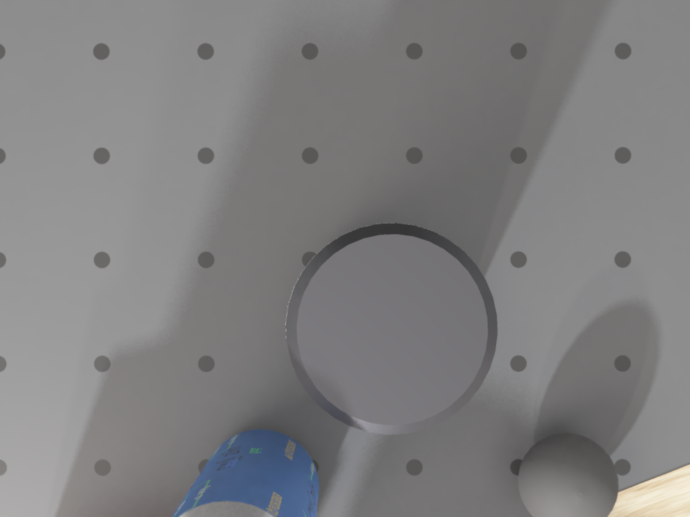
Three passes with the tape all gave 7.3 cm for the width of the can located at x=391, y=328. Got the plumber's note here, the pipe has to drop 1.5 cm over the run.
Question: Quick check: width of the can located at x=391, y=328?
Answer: 7.3 cm

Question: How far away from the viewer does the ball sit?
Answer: 39.7 cm

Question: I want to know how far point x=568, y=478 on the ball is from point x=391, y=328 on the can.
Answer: 12.3 cm

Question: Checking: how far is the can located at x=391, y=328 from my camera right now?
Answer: 32.8 cm

